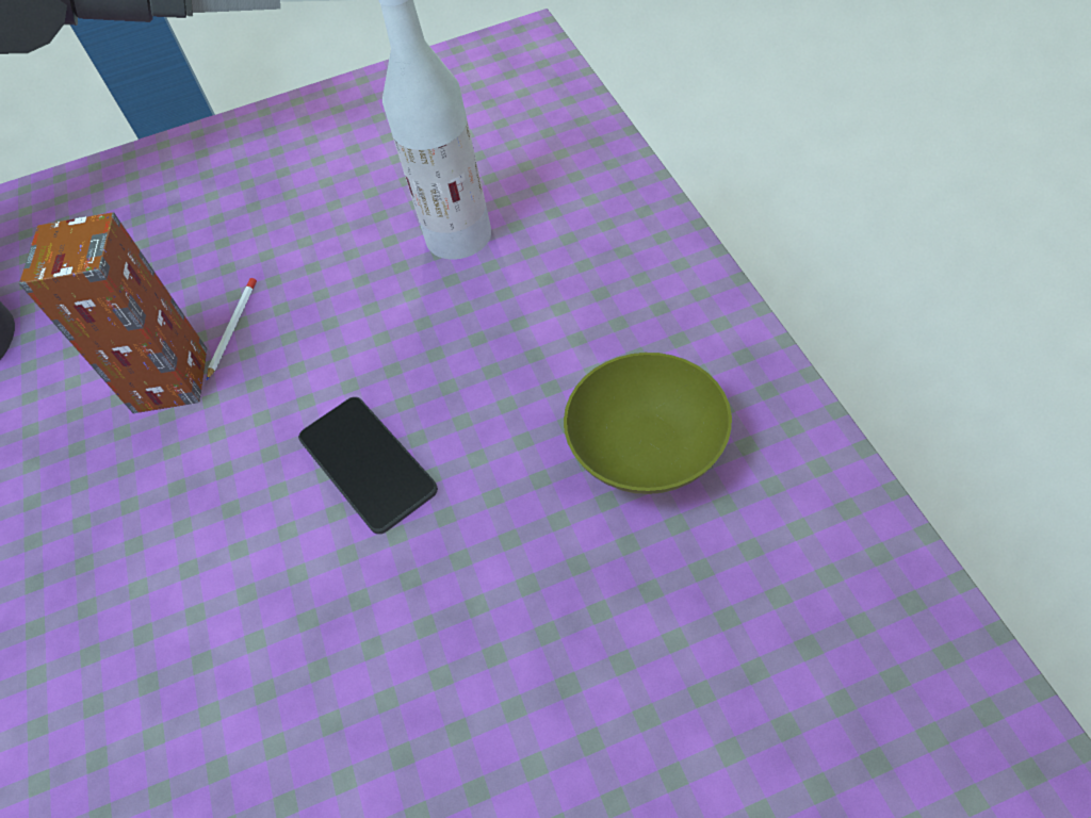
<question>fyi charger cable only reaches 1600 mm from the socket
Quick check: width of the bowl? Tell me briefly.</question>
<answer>Looks like 147 mm.</answer>
